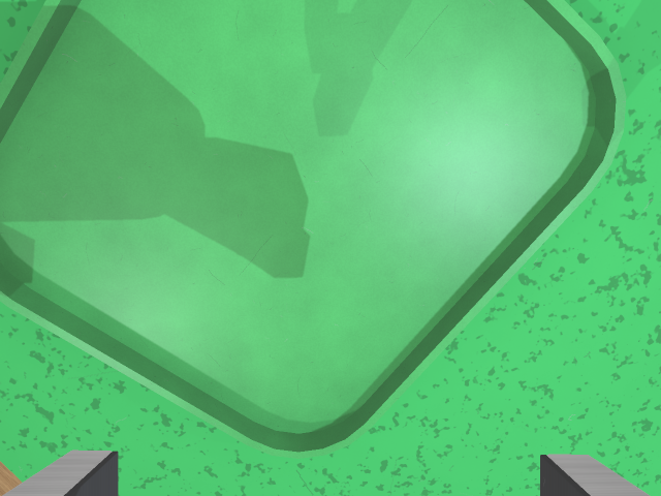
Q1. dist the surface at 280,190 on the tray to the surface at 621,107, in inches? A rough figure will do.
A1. Estimated: 6 inches.

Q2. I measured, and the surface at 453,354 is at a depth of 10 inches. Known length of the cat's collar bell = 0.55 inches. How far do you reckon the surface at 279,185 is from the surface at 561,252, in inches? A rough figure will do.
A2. 6 inches

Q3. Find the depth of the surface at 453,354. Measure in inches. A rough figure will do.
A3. 10 inches from the camera.

